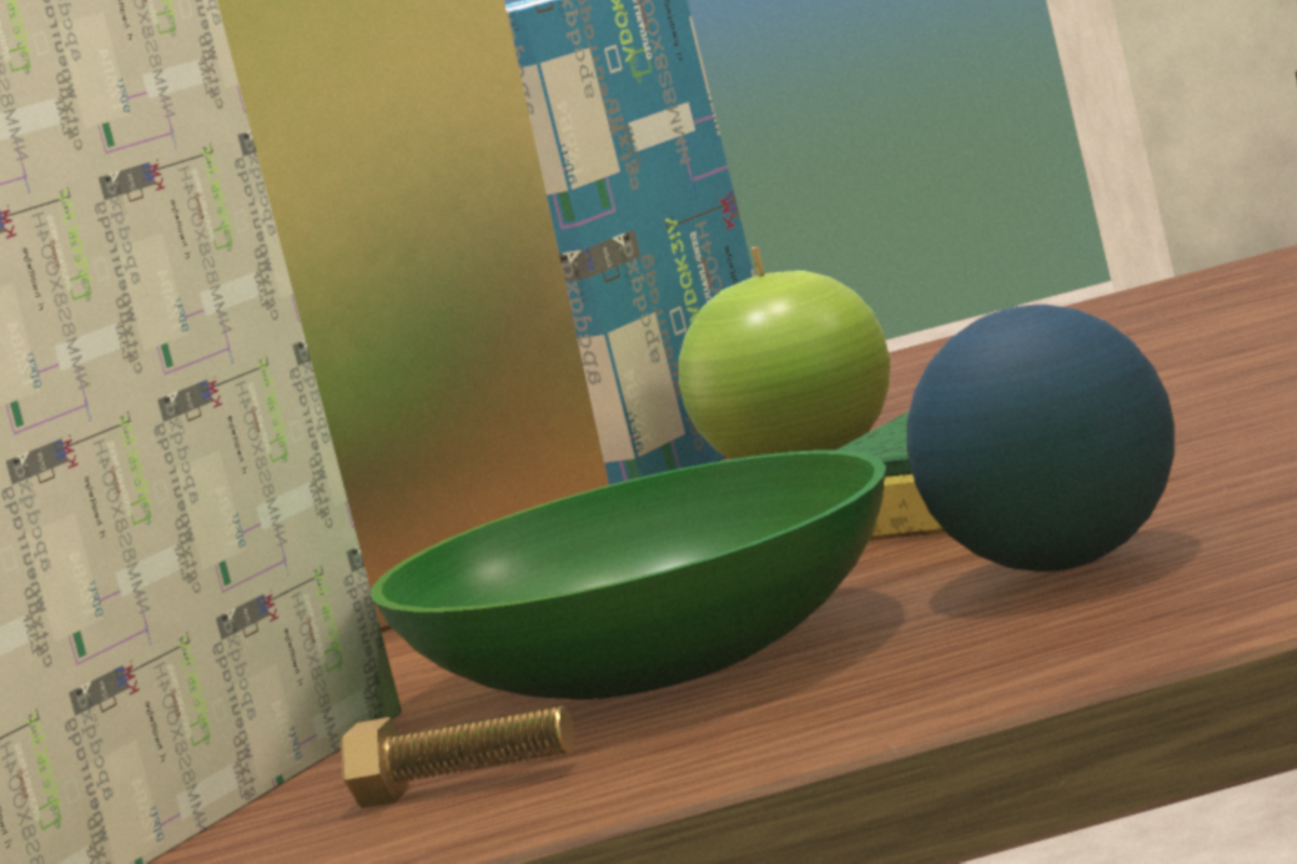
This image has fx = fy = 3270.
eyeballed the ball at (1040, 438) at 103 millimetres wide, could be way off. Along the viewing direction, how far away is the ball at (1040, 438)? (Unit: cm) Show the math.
Real size ≈ 6.9 cm
Edges: (921, 497), (1158, 378)
Apparent size = √((1158 − 921)² + (497 − 378)²) = 265 px
Distance from the camera = focal length × real size ÷ apparent size = 3270 × 6.9 ÷ 265 = 85.1 cm
